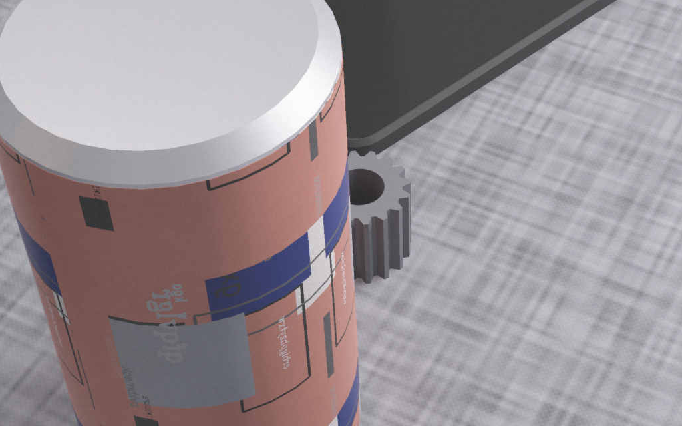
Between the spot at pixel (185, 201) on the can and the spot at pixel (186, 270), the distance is 1.8 centimetres.
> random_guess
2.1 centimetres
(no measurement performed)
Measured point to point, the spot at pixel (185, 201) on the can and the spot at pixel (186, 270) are 1.8 centimetres apart.
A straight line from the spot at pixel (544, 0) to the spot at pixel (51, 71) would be 22.2 centimetres long.
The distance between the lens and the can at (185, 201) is 24.4 centimetres.
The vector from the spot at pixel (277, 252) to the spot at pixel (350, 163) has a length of 11.4 centimetres.
